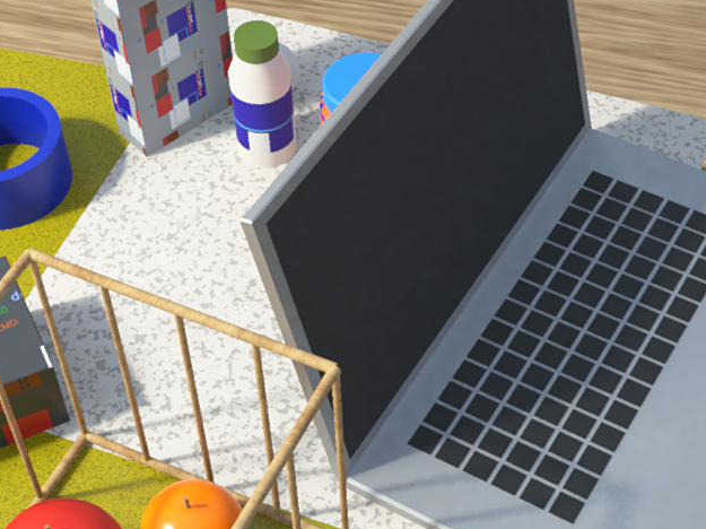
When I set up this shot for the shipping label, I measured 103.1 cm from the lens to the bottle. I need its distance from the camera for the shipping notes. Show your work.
Distance ≈ 103.1 cm (given)
Answer: 103.1 cm
